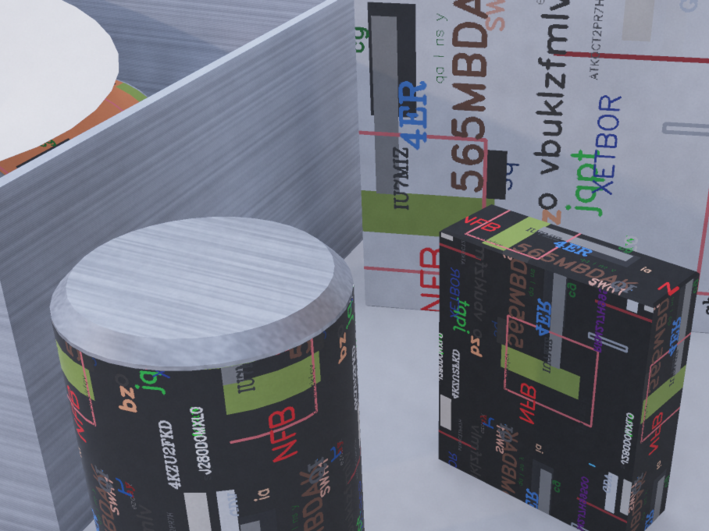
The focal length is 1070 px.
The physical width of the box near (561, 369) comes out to 8 centimeters.
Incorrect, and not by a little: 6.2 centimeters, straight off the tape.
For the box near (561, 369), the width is 6.2 centimeters.
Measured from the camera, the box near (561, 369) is 25 centimeters away.
